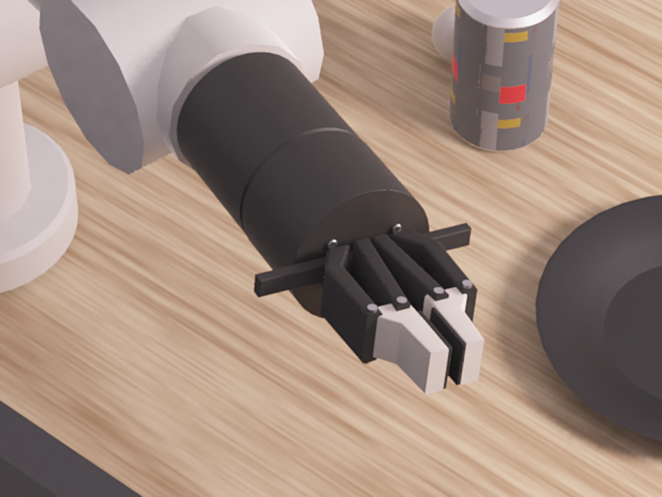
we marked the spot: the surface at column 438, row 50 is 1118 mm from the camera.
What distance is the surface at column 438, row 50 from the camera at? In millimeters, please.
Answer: 1118
